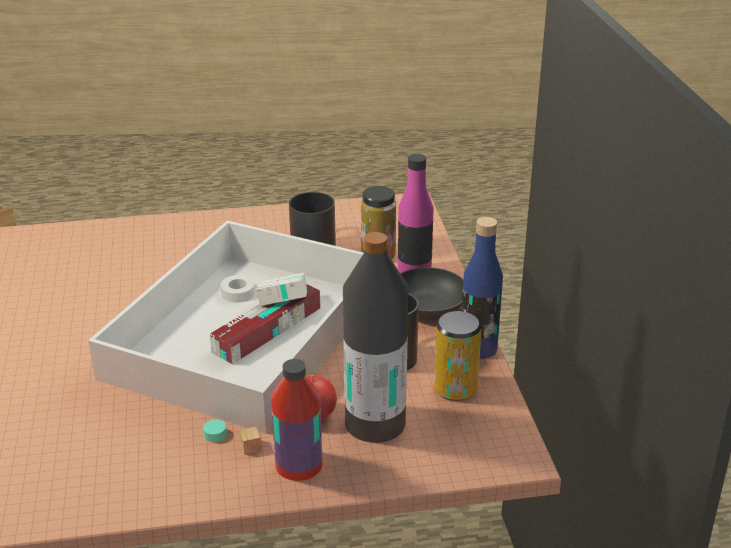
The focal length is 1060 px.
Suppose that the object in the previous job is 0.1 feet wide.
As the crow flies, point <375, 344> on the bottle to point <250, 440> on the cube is 0.8 feet.
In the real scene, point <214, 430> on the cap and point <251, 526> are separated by 0.6 feet, point to point.
